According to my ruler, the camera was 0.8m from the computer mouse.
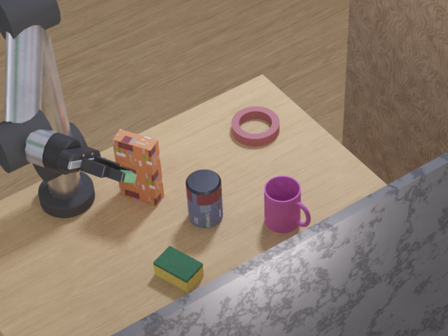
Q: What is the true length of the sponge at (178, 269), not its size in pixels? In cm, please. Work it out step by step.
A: Depth ≈ 224.8 cm
Edge pixels: (158, 257), (199, 280)
Size in the image = √((199 − 158)² + (280 − 257)²) = 47 px
Focal length ≈ 1110 px
Physical size = depth × size in the image ÷ focal length = 224.8 × 47 ÷ 1110 = 9.5 cm
